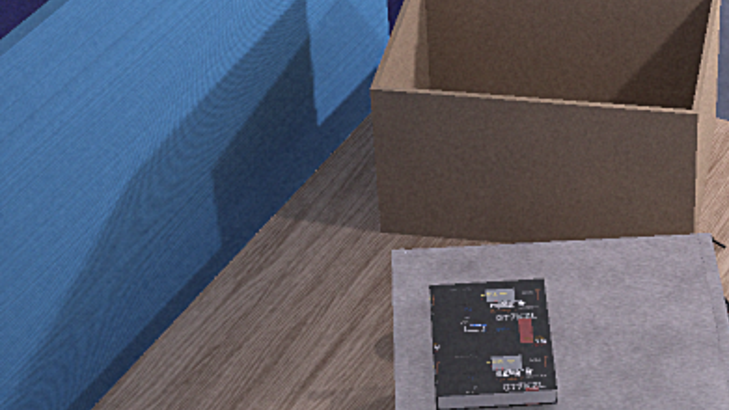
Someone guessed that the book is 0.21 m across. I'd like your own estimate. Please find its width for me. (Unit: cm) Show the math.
Distance ≈ 223.9 cm
Opposite edges: (434, 348), (551, 340)
Size in the image = √((551 - 434)² + (348 - 340)²) = 117 px
Focal length ≈ 2240 px
Actual size = distance · size in the image / focal length = 223.9 · 117 / 2240 = 11.7 cm
